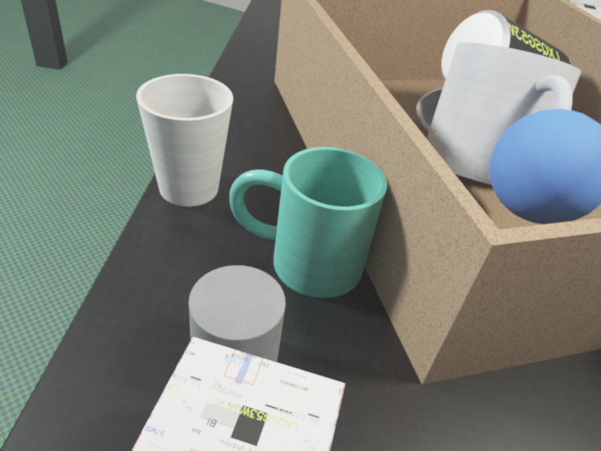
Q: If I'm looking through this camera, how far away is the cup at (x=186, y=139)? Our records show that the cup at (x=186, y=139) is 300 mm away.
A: 300 mm.
